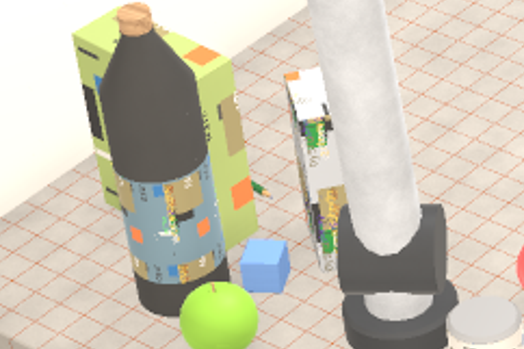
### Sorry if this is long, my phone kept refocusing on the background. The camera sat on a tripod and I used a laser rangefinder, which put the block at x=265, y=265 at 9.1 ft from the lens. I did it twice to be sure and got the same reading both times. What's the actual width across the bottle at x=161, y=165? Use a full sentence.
The bottle at x=161, y=165 measures 0.3 ft across.

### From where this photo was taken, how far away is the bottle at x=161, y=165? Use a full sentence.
The z-distance from the camera to the bottle at x=161, y=165 is 8.8 ft.

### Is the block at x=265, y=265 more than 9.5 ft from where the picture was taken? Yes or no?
No.

